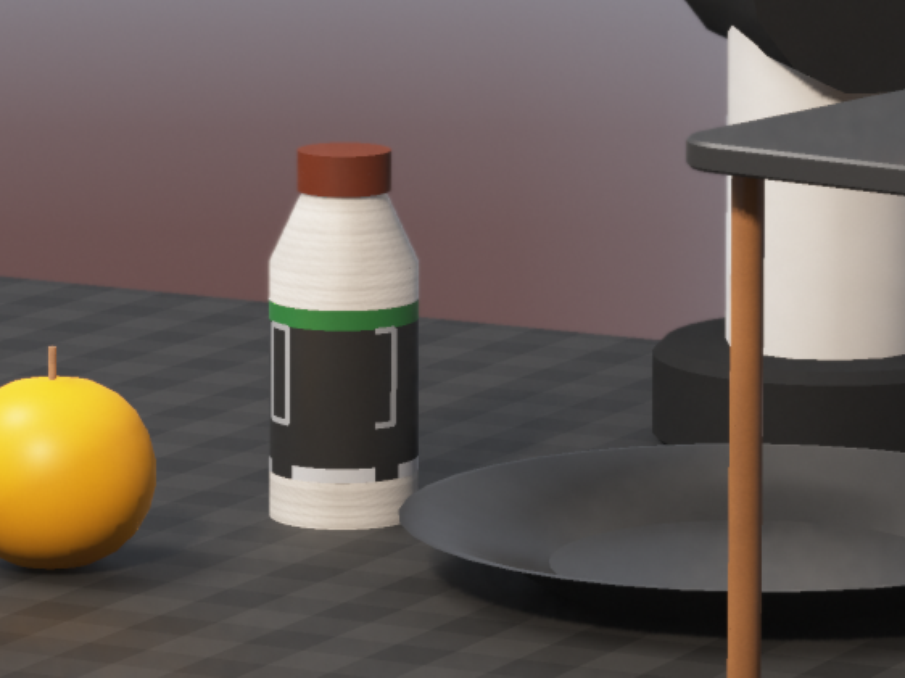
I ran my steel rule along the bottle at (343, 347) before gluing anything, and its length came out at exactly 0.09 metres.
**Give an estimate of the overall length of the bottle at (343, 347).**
0.09 metres

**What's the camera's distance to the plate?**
about 1.47 metres

